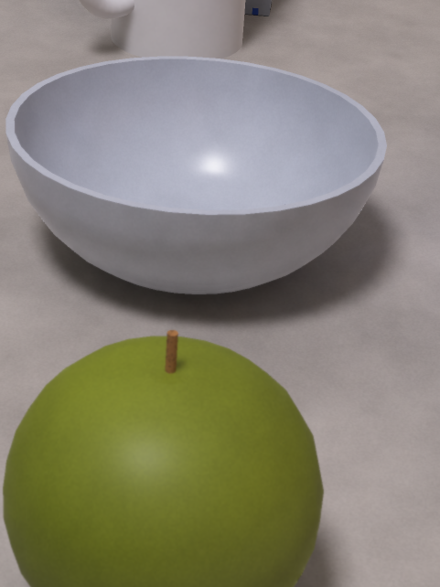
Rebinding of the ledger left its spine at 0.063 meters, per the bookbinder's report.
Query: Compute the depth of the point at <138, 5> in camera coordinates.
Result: 0.644 meters.
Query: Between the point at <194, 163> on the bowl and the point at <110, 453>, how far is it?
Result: 0.254 meters.
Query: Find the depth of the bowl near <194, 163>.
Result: 0.524 meters.
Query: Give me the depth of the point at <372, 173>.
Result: 0.44 meters.
